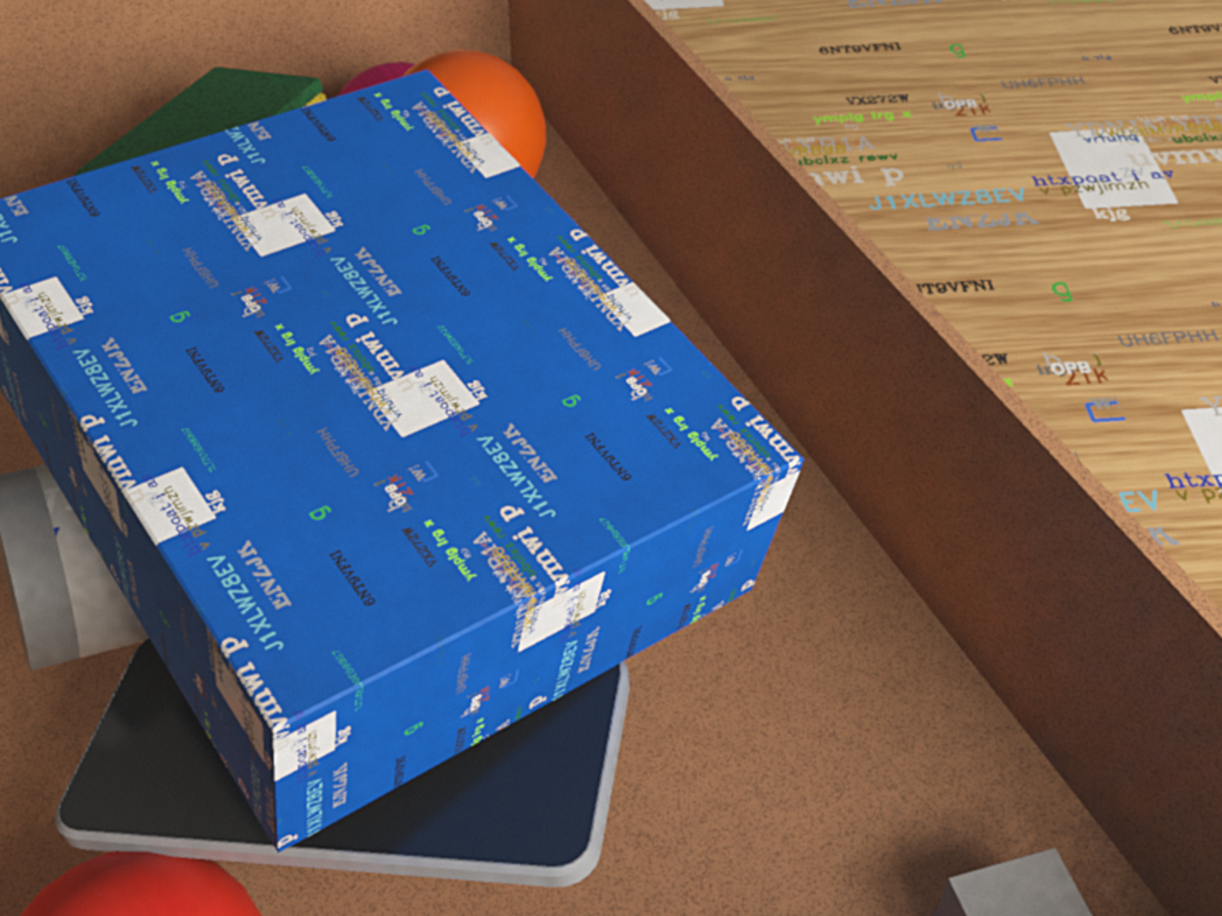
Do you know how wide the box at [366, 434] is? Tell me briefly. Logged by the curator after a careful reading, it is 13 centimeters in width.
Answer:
Based on your figure, 13 centimeters.
